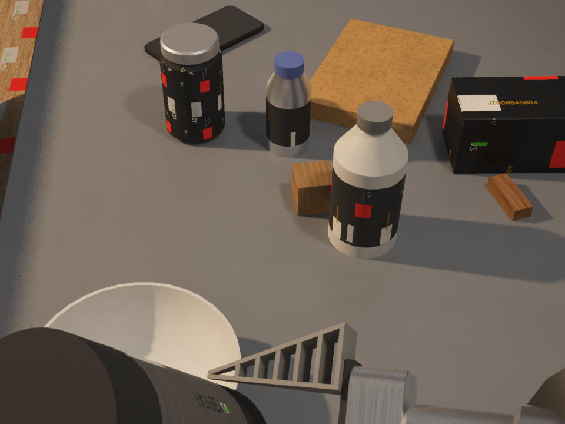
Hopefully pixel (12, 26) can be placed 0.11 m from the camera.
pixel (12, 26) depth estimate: 2.206 m.
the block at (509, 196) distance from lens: 0.84 m.
